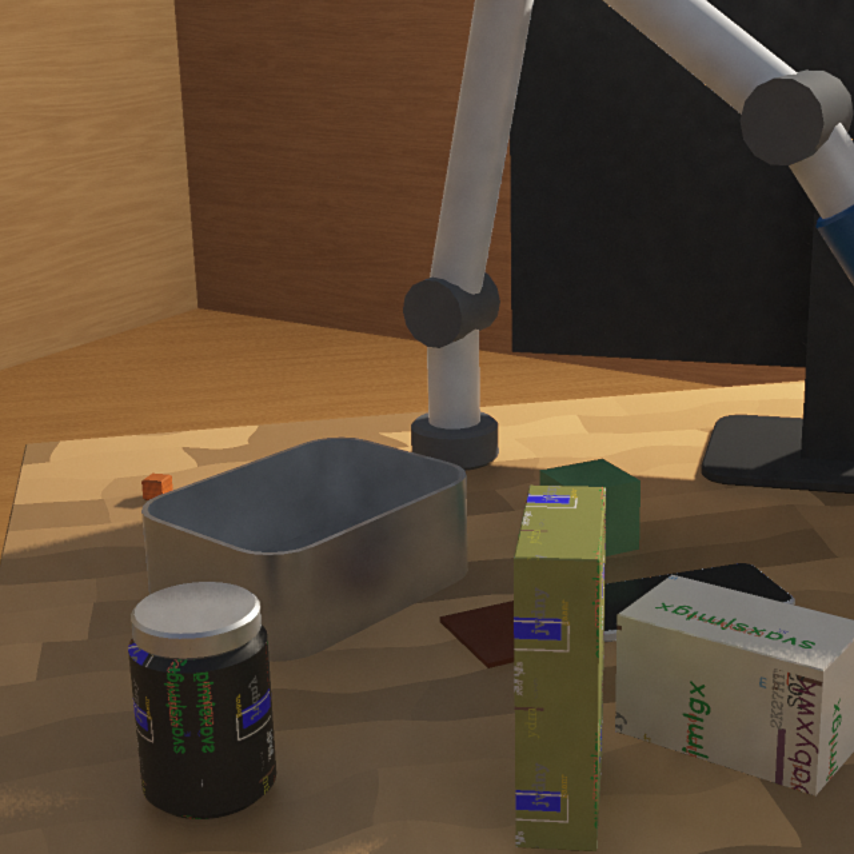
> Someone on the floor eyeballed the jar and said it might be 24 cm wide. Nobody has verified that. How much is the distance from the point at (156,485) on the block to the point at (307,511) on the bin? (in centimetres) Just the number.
15.5
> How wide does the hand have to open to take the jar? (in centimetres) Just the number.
7.1
